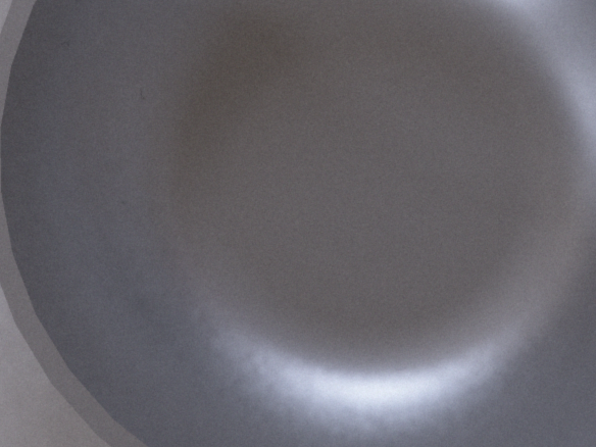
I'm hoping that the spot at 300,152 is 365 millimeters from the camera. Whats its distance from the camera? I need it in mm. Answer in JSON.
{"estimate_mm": 317}
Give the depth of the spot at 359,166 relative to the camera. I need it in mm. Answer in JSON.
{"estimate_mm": 316}
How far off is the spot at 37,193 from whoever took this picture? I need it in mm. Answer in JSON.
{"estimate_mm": 298}
